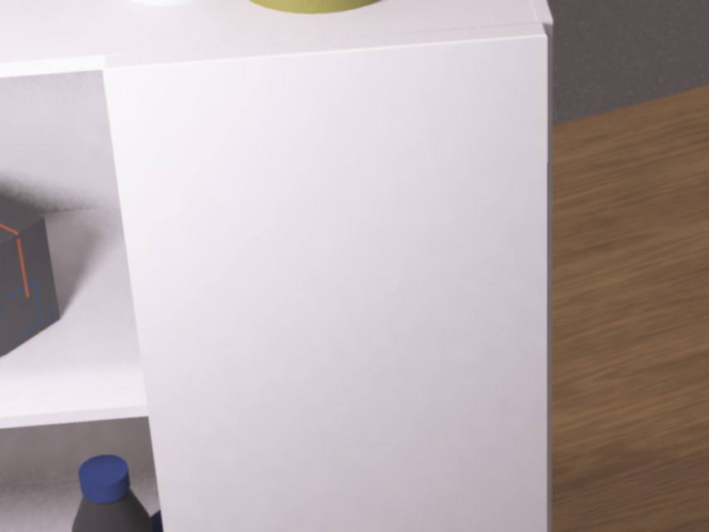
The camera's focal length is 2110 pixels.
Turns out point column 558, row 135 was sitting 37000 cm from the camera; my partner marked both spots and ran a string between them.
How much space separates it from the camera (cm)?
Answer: About 230.6 cm, going by the photo. Is 37000 cm a typo?
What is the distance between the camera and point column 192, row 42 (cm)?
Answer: 107.5 cm.
